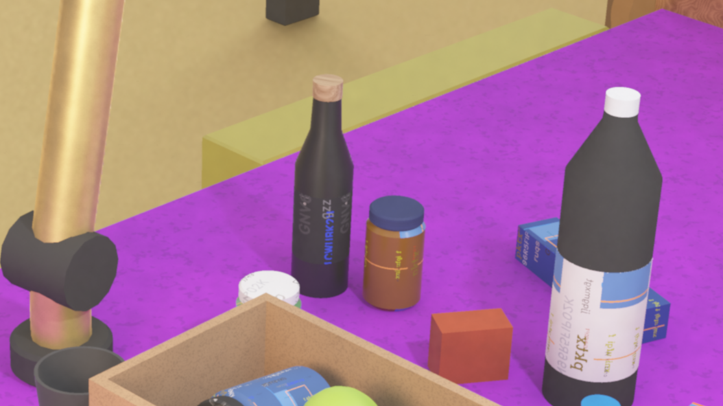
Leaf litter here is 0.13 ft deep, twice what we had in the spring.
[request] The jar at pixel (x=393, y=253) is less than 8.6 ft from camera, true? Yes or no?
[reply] Yes
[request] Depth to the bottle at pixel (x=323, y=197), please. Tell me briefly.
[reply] The camera is 6.3 ft from the bottle at pixel (x=323, y=197).
